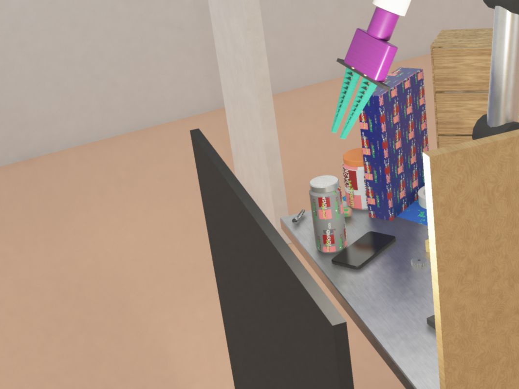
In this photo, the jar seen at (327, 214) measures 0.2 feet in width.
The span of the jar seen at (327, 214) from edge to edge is 0.2 feet.
